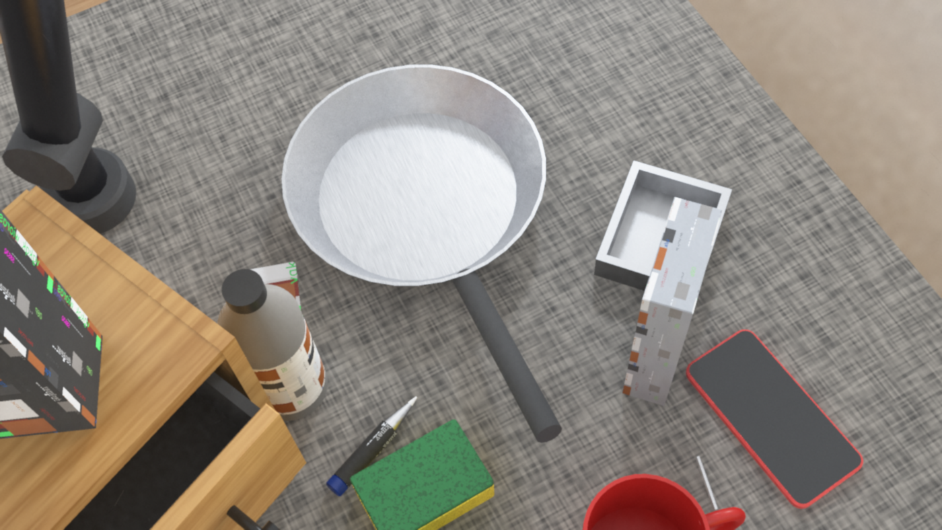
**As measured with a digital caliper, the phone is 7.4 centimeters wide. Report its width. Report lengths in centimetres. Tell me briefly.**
According to the information above, 7.4 cm.

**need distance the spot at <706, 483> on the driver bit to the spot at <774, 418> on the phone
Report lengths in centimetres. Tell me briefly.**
It comes to 8.2 cm.

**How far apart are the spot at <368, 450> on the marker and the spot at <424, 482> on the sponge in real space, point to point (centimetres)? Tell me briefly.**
6.4 cm

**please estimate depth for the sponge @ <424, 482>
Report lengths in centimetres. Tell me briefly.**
It's 87.1 cm away.

